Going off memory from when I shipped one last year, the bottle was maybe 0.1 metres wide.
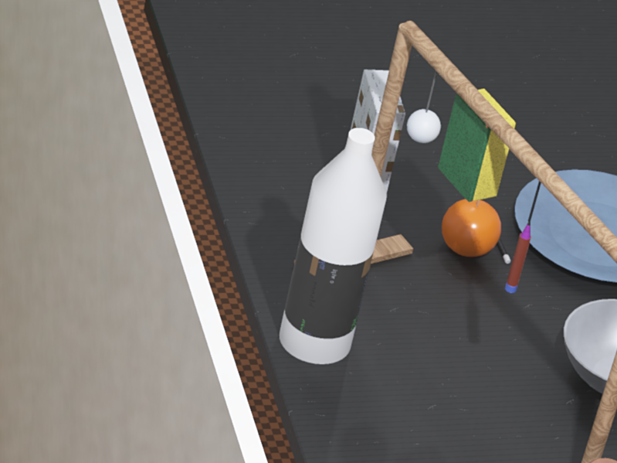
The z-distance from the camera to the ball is 3.45 metres.
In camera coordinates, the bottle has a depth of 3.4 metres.
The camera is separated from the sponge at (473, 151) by 3.39 metres.
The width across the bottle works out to 0.09 metres.
